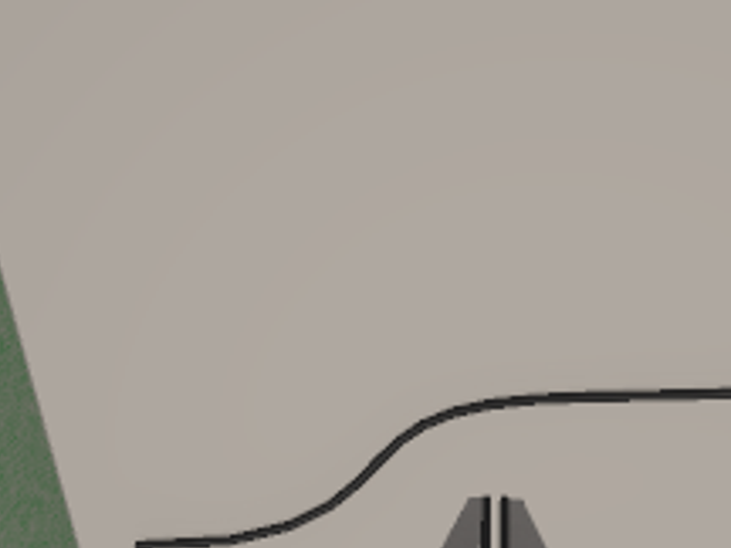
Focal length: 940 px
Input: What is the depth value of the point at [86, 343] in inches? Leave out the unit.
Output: 13.8
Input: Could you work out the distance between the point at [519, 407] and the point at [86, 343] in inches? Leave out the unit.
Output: 6.1
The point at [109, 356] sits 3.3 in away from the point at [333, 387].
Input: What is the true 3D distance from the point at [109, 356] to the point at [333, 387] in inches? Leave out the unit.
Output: 3.3
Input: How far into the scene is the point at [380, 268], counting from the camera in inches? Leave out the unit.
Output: 13.7
